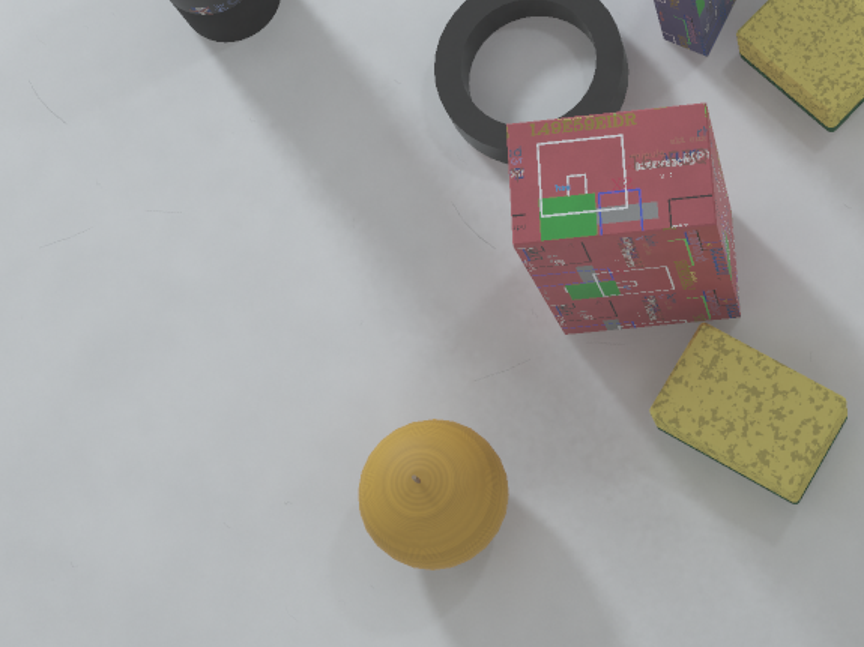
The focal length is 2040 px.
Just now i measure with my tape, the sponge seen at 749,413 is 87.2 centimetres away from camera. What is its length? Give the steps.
Depth = 87.2 cm, as given
Endpoints: (673, 369), (825, 454)
Size in pixels = sqrt((825 - 673)^2 + (454 - 369)^2) = 174 px
Real size = depth * size in pixels / focal length = 87.2 * 174 / 2040 = 7.4 cm
